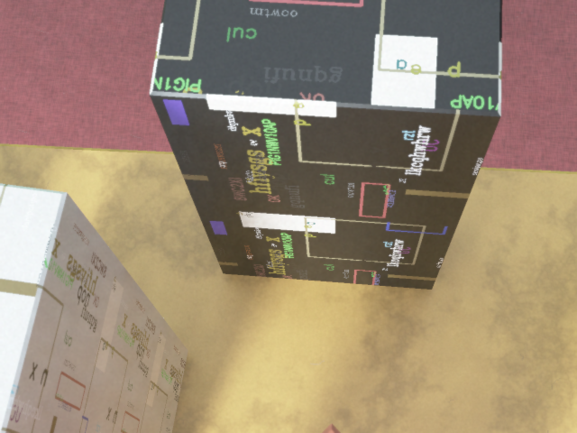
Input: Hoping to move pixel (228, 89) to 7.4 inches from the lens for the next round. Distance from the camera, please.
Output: 9 inches
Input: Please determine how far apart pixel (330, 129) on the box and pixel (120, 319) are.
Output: 3.3 inches
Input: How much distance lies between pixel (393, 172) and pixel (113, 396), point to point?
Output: 4.2 inches
